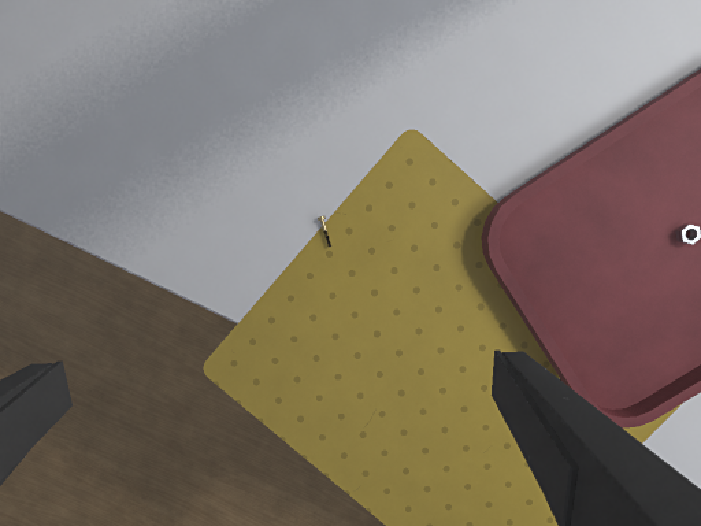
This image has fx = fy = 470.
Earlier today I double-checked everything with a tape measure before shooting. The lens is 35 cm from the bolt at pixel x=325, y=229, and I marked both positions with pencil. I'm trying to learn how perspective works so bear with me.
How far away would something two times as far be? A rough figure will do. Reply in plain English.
That would be 70 cm.

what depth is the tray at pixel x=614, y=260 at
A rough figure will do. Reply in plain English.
Seen from the camera, the tray at pixel x=614, y=260 lies at a depth of 35 cm.

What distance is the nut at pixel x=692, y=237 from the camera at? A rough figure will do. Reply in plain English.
The distance from the camera to the nut at pixel x=692, y=237 is 35 cm.

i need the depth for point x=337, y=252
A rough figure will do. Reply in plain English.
Point x=337, y=252 sits 36 cm from the camera.

